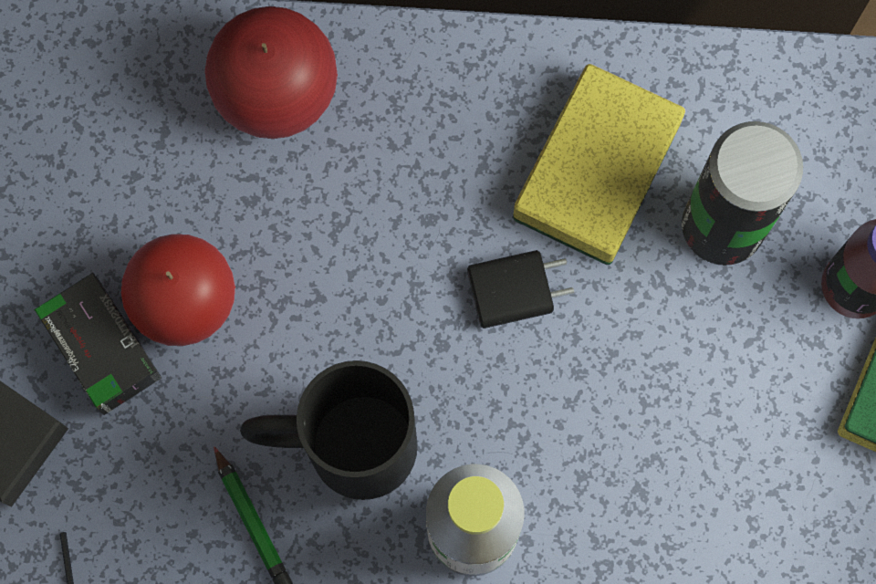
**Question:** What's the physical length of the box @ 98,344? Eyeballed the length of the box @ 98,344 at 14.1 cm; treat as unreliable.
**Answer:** around 7.8 cm

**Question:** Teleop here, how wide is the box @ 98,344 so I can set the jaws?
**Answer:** around 4.2 cm

